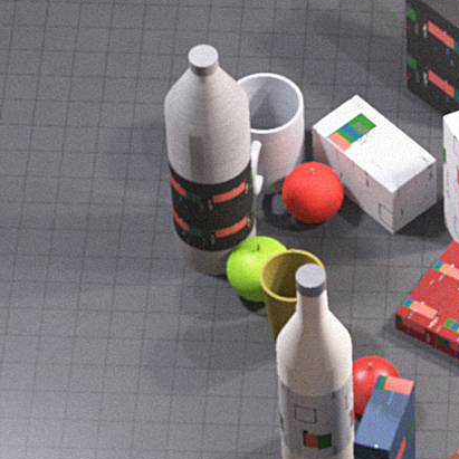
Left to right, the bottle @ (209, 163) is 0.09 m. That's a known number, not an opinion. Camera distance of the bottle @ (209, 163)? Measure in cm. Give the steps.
True size = 9.0 cm (as stated)
Edges: (168, 162), (251, 156)
Apparent size = √((251 − 168)² + (162 − 156)²) = 83 px
Focal length ≈ 4590 px
Depth = focal length × true size / apparent size = 4590 × 9.0 / 83 = 497.7 cm
